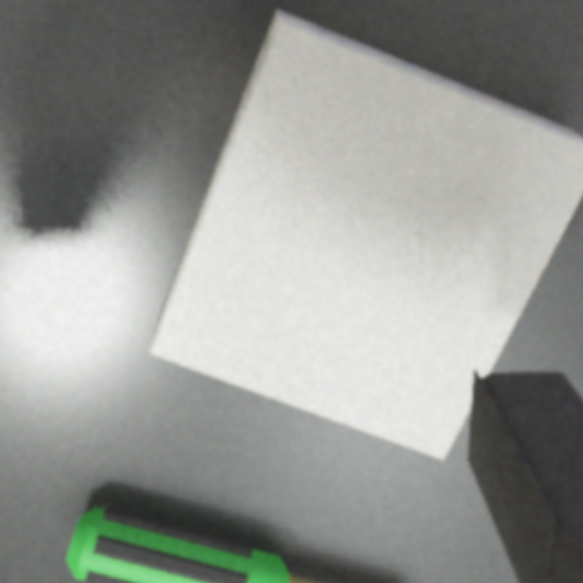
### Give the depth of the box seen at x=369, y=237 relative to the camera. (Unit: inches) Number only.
6.6

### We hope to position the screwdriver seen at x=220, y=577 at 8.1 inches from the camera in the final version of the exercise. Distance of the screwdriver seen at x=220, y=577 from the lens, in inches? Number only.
7.9

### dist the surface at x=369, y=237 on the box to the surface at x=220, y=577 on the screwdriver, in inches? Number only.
3.4

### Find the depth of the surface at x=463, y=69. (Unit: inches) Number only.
7.1

